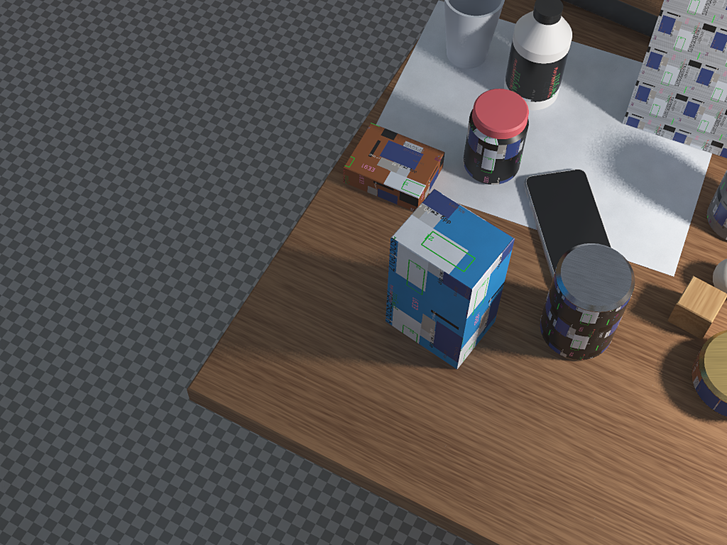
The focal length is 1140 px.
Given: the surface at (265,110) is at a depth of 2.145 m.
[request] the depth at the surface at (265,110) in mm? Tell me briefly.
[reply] According to the information above, 2145mm.
